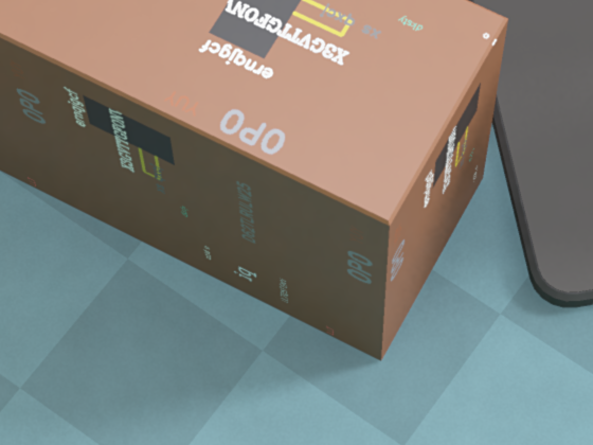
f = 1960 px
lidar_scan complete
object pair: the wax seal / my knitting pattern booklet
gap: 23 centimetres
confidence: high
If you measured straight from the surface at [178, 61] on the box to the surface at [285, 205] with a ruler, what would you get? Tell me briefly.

Roughly 4.3 centimetres.

